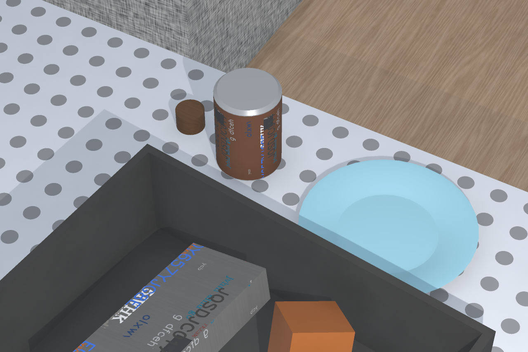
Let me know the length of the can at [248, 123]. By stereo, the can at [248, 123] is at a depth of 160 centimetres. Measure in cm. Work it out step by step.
Depth = 160.0 cm (given)
Opposite edges: (247, 68), (247, 180)
Apparent size = 180 - 68 = 112 px
Focal length ≈ 1260 px
True size = depth * apparent size / focal length = 160.0 * 112 / 1260 = 14.2 cm
